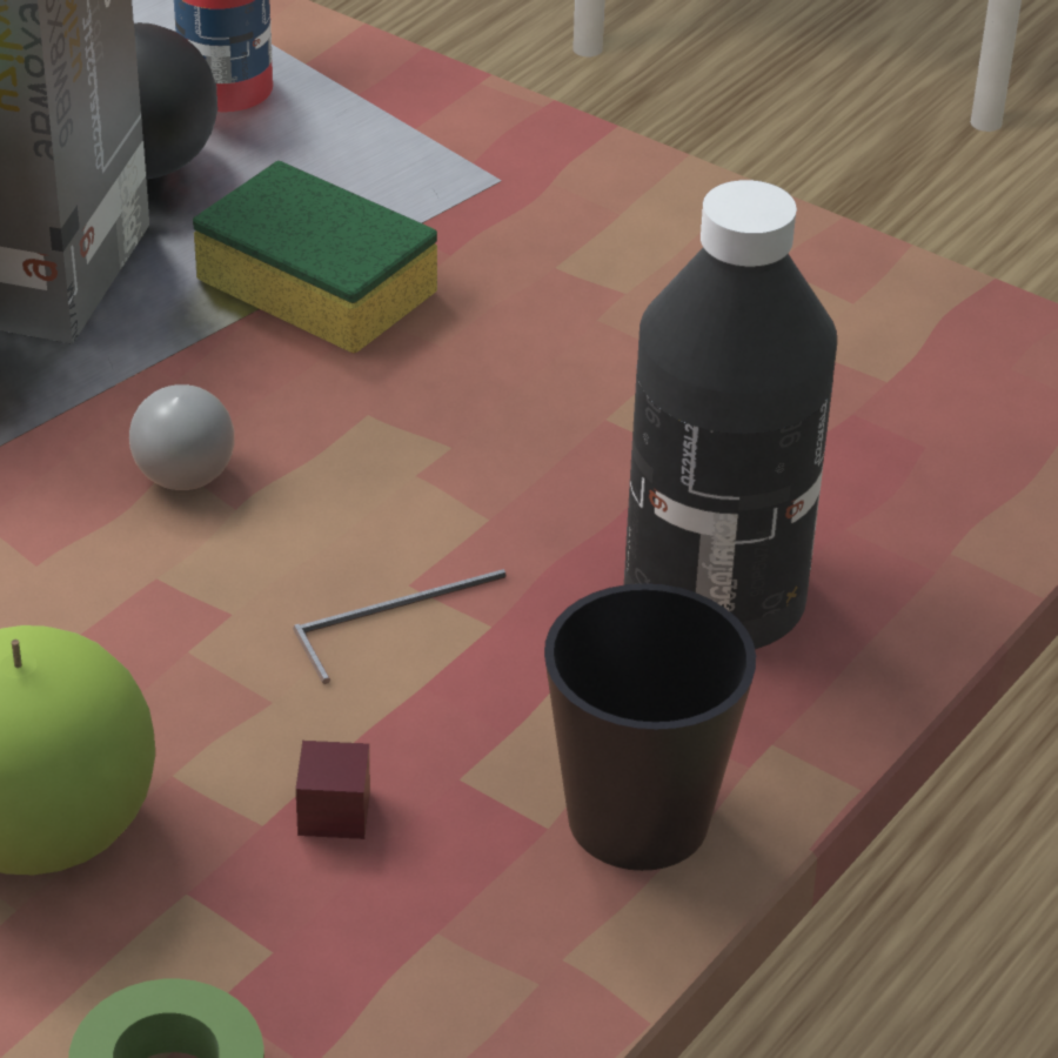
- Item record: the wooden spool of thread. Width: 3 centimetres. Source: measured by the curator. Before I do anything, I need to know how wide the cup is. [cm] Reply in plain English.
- I'd put it at 6cm.
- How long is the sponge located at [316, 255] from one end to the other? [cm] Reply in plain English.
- It's about 9.5cm long.
